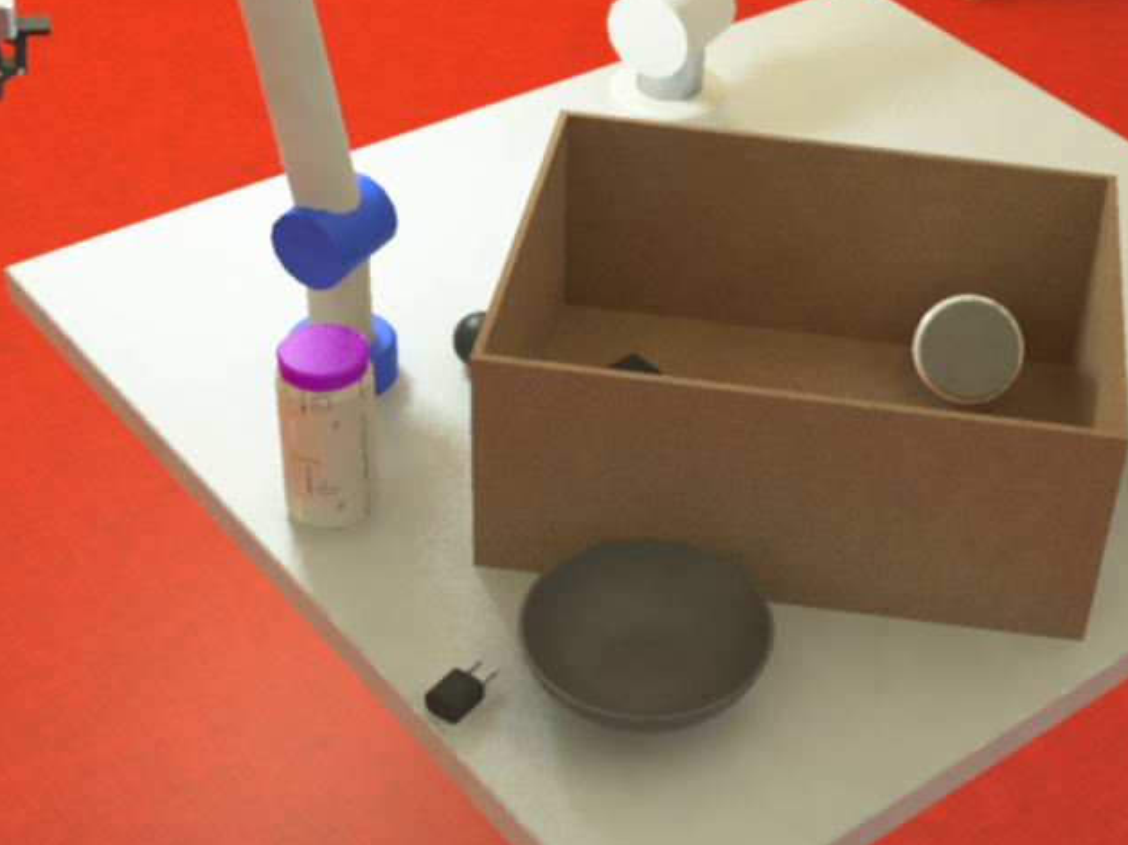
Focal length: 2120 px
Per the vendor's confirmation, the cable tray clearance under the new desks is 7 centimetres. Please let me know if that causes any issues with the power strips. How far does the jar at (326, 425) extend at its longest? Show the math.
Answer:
Depth: about 136.7 cm
Edges: (321, 324), (331, 526)
Size in pixels = sqrt((331 - 321)^2 + (526 - 324)^2) = 202 px
Actual size = depth * size in pixels / focal length = 136.7 * 202 / 2120 = 13.0 cm
